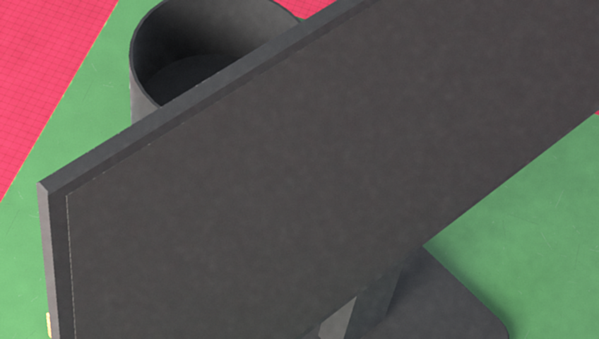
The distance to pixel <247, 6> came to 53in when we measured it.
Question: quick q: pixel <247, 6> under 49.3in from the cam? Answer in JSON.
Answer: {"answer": false}

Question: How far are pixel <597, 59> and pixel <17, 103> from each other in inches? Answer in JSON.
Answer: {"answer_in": 63.6}

